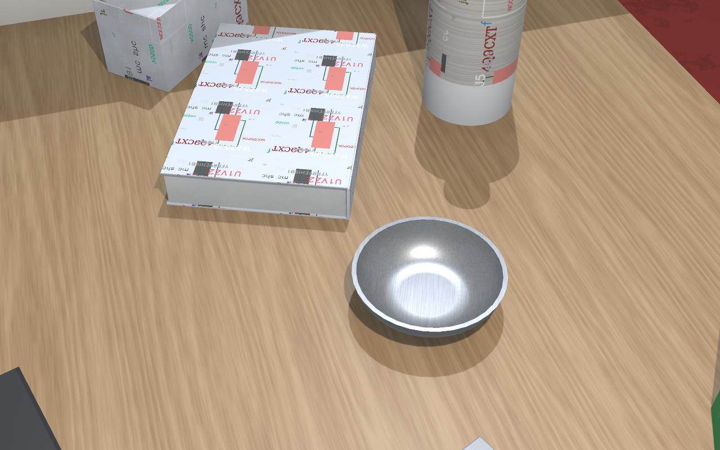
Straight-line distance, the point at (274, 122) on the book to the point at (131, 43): 158mm.
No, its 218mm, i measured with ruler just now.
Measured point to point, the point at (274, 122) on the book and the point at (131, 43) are 218mm apart.
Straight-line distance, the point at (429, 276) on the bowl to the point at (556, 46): 442mm.
